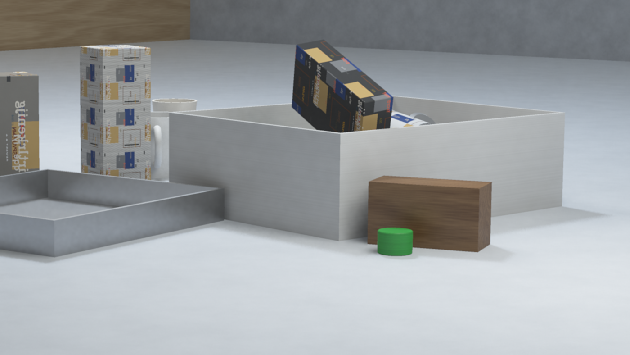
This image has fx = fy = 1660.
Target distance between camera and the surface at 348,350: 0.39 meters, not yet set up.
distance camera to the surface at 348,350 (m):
1.34
